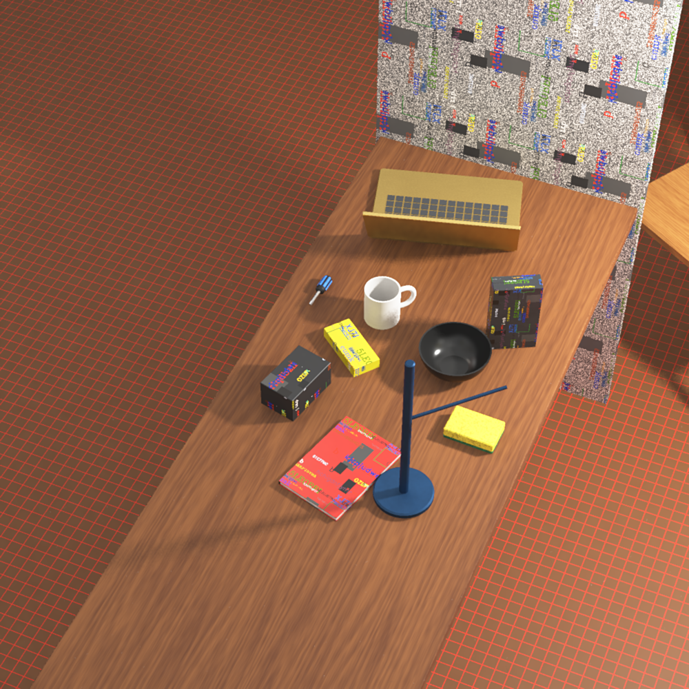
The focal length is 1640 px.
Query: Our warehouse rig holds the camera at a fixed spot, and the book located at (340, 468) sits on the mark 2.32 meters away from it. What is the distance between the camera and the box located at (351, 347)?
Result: 2.46 meters
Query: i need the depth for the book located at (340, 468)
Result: 2.32 meters
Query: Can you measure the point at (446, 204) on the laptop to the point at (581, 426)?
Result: 0.57 meters
